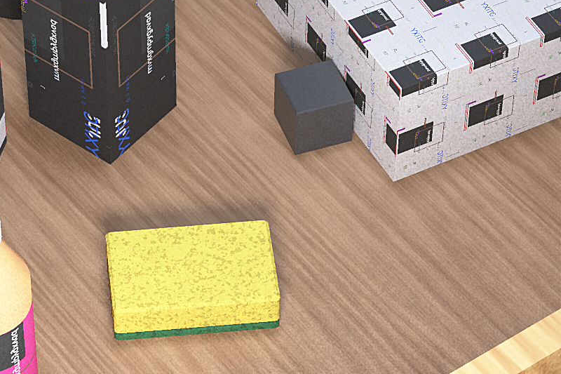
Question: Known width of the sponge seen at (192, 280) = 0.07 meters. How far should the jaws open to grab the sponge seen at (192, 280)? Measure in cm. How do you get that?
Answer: Physical span ≈ 7.0 cm (given)
There's nothing to calculate: the width is 7.0 cm.
